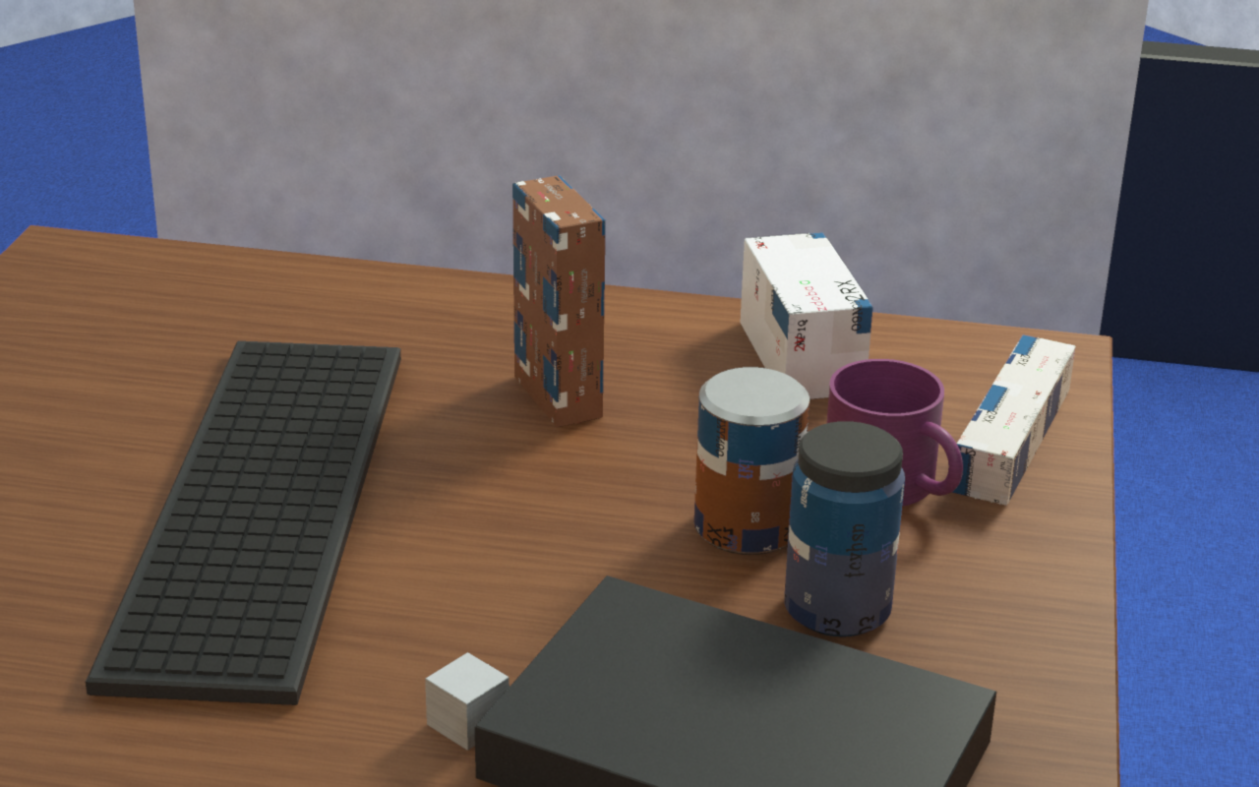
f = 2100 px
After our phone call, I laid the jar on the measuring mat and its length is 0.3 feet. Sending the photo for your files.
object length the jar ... 0.3 feet
